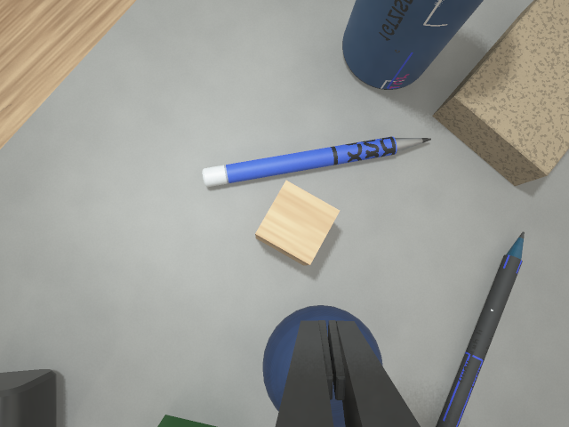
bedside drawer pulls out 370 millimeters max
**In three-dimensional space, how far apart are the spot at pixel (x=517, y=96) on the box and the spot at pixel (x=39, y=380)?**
278 millimeters

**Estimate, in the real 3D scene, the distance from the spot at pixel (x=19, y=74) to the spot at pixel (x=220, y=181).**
134 millimeters

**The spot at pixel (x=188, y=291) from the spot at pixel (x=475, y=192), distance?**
174 millimeters

